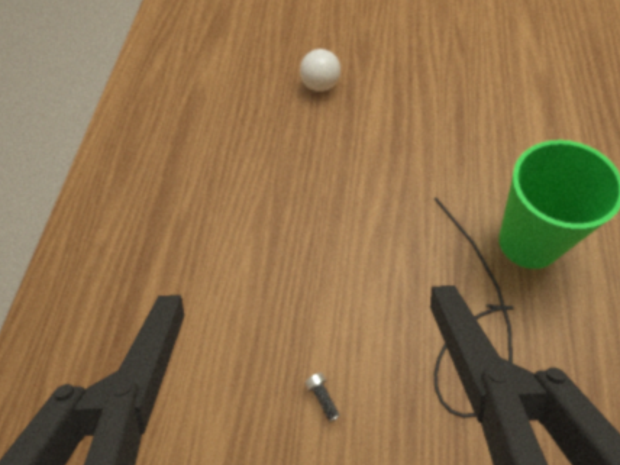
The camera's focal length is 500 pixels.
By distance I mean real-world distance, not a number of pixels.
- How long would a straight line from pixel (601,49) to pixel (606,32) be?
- about 0.025 metres
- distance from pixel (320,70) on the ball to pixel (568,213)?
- about 0.245 metres
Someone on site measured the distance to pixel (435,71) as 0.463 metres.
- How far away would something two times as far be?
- 0.926 metres
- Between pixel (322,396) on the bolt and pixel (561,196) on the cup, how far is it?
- about 0.215 metres
